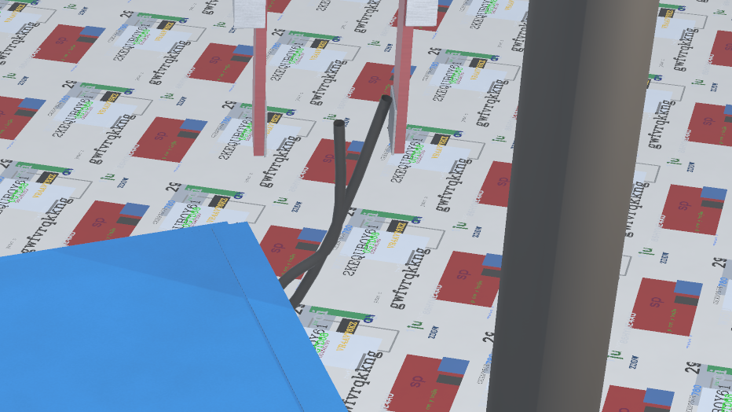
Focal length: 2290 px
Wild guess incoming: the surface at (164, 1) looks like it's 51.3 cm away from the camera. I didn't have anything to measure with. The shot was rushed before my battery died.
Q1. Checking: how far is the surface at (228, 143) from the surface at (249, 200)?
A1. 18.3 cm

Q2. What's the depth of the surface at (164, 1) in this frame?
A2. 408.6 cm

